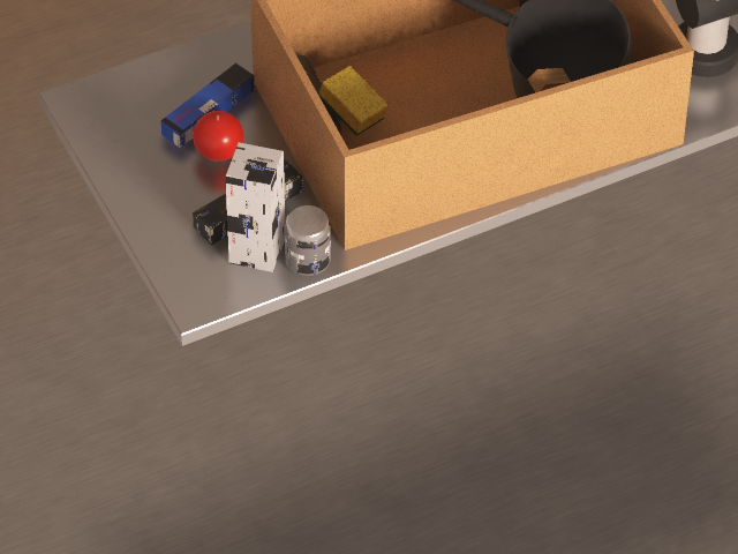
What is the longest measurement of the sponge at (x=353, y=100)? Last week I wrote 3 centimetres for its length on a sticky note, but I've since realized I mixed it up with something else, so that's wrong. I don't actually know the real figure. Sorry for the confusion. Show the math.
Depth ≈ 533.9 cm
Edge pixels: (330, 77), (375, 123)
Size in pixels = √((375 - 330)² + (123 - 77)²) = 64 px
Focal length ≈ 3290 px
Actual size = depth · size in pixels / focal length = 533.9 · 64 / 3290 = 10.4 cm
